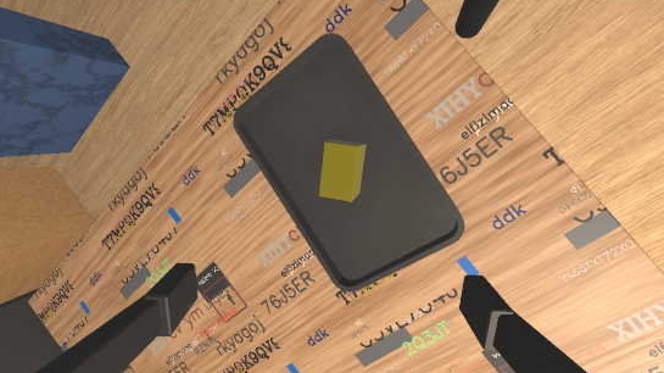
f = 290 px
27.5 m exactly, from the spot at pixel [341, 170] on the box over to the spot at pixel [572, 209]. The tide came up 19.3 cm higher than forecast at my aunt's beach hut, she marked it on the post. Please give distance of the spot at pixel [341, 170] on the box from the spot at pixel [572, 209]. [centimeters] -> I think there's been a mix-up: it looks like 27.5 cm, not 27.5 m.
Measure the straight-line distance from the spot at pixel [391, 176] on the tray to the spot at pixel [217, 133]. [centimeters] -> 27.8 cm
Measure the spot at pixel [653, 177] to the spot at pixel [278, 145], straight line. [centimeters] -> 126.6 cm
